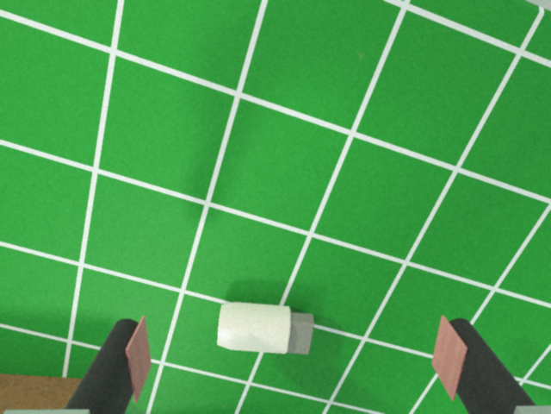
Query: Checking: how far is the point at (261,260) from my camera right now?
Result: ~159 mm
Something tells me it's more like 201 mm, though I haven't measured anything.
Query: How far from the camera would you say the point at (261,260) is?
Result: ~159 mm
